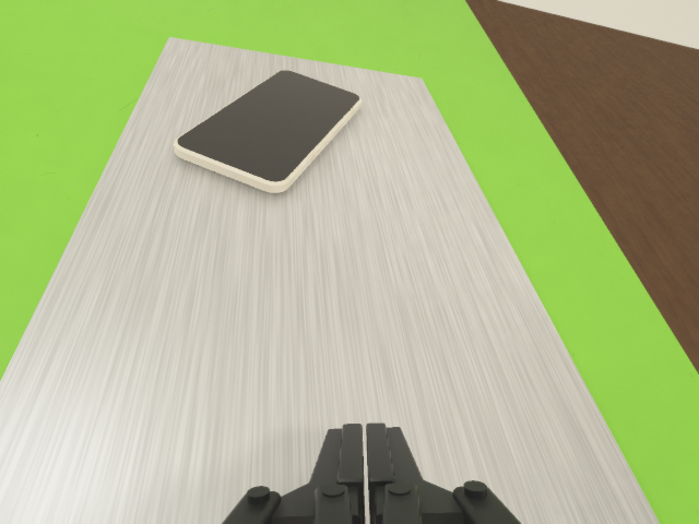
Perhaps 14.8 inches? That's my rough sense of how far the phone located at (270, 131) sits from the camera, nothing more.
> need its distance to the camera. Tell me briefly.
Roughly 11.7 inches from the viewpoint.
